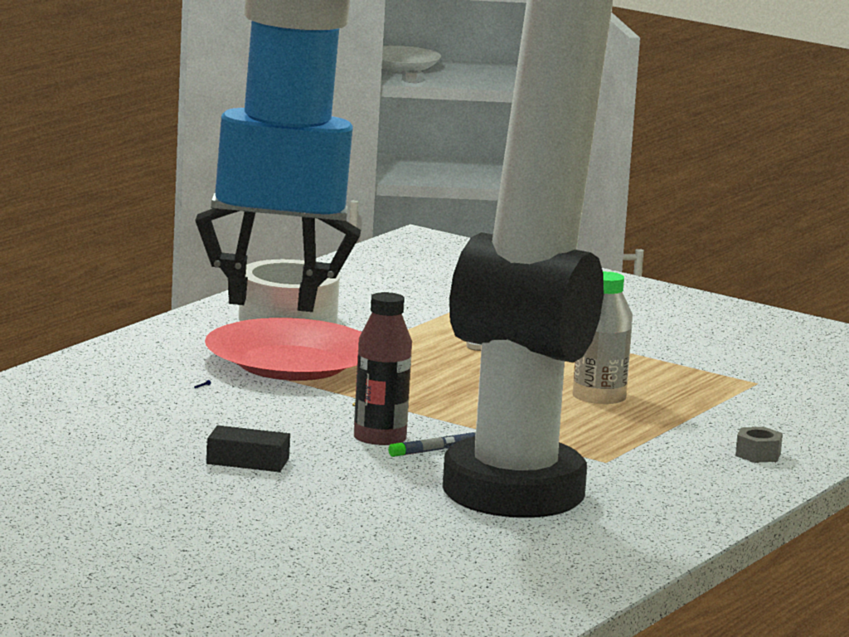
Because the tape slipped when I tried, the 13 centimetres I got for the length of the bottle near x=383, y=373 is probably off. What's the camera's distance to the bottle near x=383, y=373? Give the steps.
Actual size: about 13.7 cm
Endpoints: (379, 445), (388, 292)
Size in pixels = sqrt((388 - 379)^2 + (445 - 292)^2) = 153 px
Focal length: about 3310 px
Depth = focal length * actual size / size in pixels = 3310 * 13.7 / 153 = 296.4 cm
